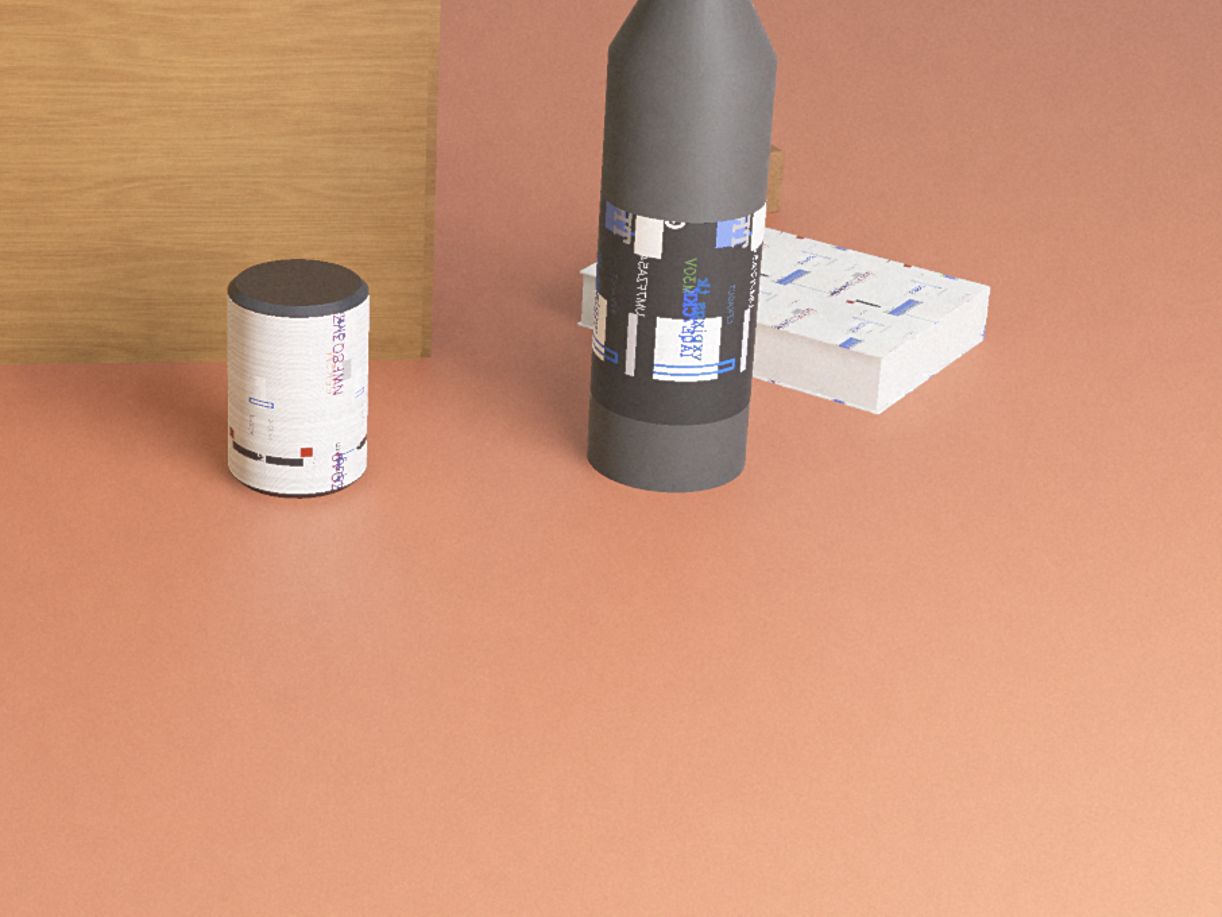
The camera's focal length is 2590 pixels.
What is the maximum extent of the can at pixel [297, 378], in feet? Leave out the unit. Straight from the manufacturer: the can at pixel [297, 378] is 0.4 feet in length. 0.4
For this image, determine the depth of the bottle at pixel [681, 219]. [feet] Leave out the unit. 4.2
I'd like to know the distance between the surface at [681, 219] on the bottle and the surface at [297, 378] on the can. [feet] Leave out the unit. 0.7
